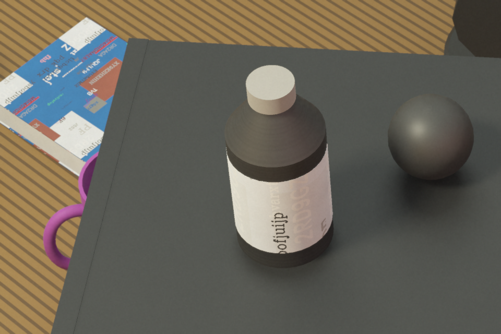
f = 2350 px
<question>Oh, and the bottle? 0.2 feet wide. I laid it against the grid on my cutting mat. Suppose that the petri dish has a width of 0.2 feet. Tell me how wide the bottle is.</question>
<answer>0.2 feet</answer>
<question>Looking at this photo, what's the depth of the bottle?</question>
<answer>4.6 feet</answer>
